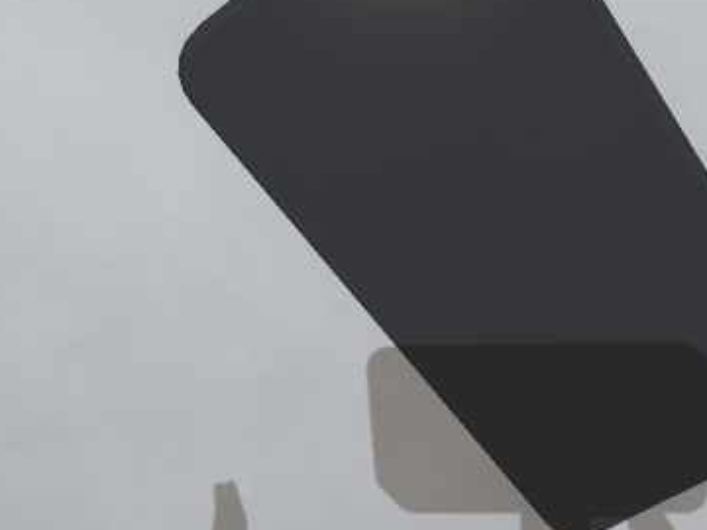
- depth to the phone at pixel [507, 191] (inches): 7.3
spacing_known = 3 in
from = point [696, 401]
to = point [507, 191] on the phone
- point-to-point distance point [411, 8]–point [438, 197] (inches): 1.7
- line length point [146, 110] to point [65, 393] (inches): 3.3
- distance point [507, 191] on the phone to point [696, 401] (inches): 3
